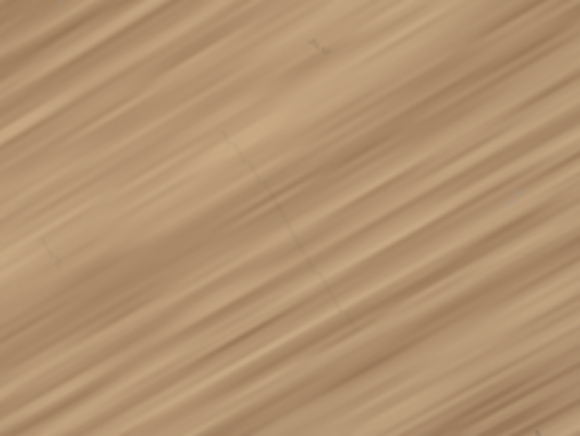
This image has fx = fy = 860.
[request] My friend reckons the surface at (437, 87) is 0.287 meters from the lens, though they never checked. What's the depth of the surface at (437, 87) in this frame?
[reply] around 0.147 meters
